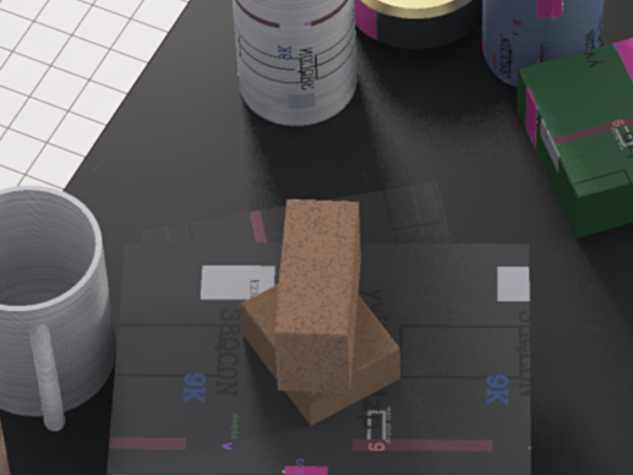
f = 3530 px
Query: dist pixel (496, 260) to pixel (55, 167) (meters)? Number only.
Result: 1.11
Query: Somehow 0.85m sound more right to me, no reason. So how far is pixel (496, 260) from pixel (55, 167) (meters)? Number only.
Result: 1.11
